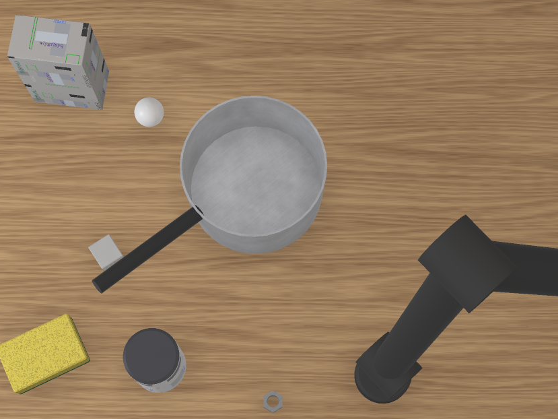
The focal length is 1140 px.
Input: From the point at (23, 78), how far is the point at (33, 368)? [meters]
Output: Looks like 0.4 metres.
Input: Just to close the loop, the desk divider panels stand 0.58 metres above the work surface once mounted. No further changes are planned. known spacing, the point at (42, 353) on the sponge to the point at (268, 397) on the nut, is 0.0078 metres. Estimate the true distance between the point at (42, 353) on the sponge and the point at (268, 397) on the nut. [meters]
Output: Roughly 0.32 metres. The 0.0078 metres figure must have the wrong number or unit.
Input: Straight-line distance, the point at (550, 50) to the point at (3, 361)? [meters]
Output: Just about 0.91 metres.
